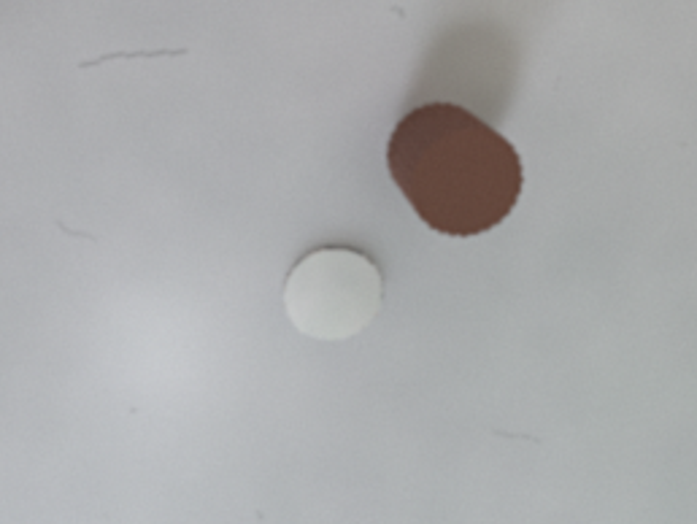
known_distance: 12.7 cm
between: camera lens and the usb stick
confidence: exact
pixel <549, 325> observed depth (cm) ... 20.3
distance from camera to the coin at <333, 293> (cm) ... 18.9
